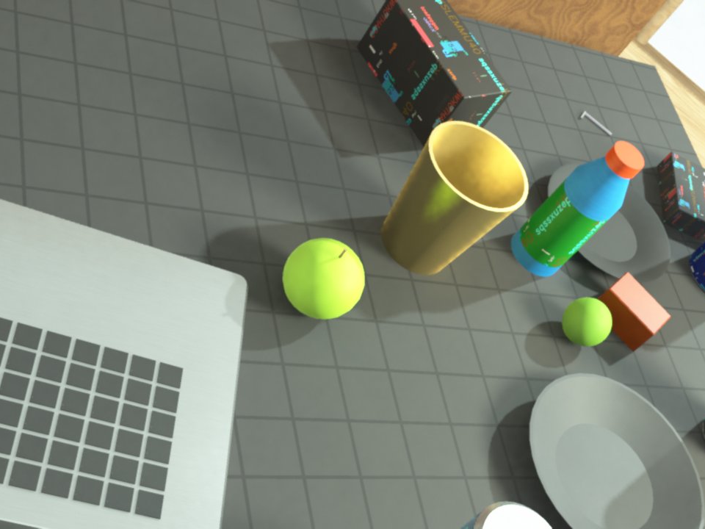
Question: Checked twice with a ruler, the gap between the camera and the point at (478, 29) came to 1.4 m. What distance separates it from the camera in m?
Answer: 1.4

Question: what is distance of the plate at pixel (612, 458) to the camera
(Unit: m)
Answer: 1.057

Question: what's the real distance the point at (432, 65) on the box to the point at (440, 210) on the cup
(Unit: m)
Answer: 0.232

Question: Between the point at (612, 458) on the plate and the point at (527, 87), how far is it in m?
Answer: 0.52

